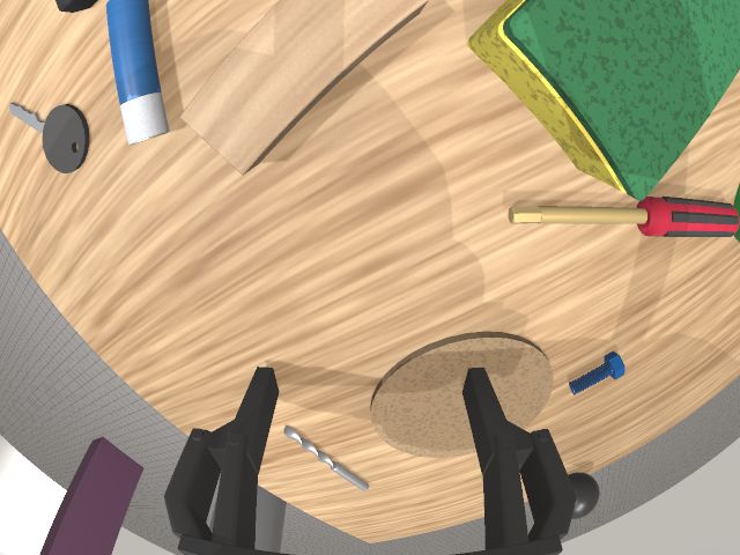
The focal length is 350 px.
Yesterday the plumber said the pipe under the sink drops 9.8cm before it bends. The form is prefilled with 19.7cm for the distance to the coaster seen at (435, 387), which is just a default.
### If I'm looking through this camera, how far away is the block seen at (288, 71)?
The block seen at (288, 71) sits 7.4cm from the camera.

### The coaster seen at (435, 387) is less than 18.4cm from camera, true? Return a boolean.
True

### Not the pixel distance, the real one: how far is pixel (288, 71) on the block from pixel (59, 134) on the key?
A straight line from pixel (288, 71) on the block to pixel (59, 134) on the key would be 10cm long.

